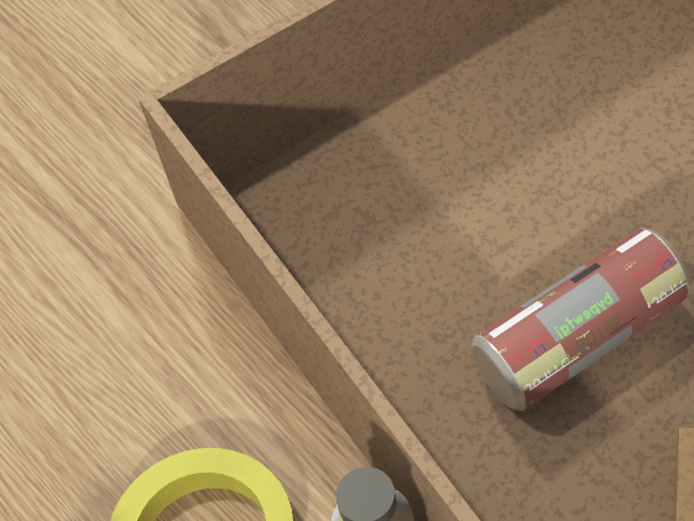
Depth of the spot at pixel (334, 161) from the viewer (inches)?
42

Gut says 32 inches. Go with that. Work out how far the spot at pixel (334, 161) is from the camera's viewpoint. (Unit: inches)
42

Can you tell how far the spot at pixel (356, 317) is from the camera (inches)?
39.5

